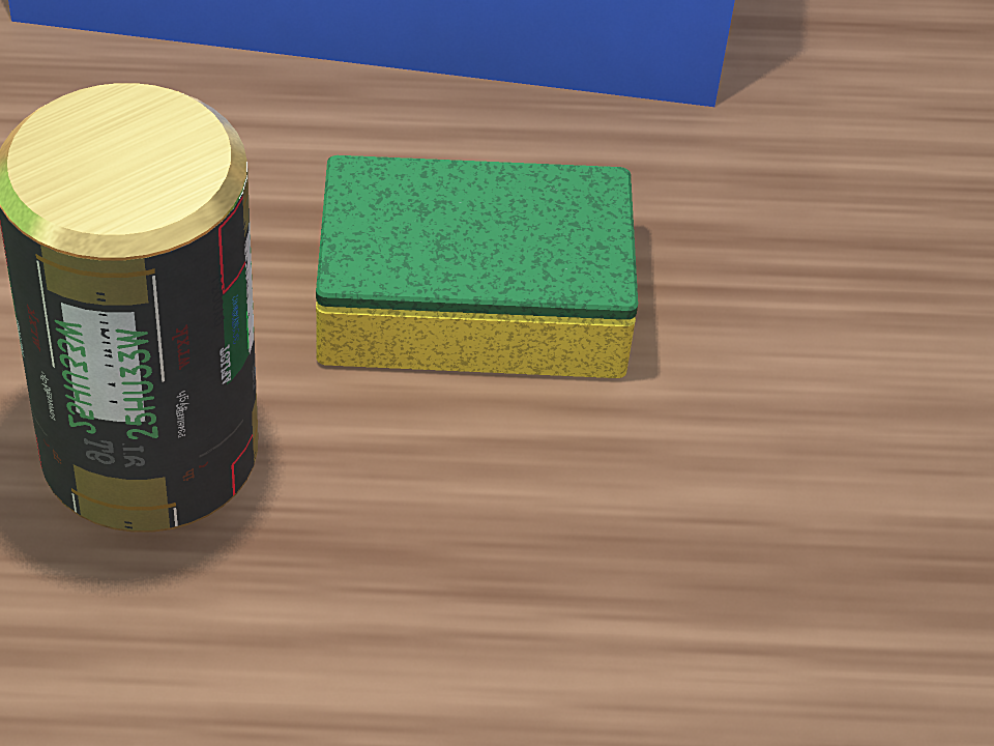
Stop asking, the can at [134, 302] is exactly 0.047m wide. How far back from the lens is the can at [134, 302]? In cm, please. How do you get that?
Real size ≈ 4.7 cm (given)
Endpoints: (14, 312), (251, 303)
Size in the image = √((251 − 14)² + (312 − 303)²) = 237 px
Focal length ≈ 2030 px
Depth = focal length × real size / size in the image = 2030 × 4.7 / 237 = 40.3 cm
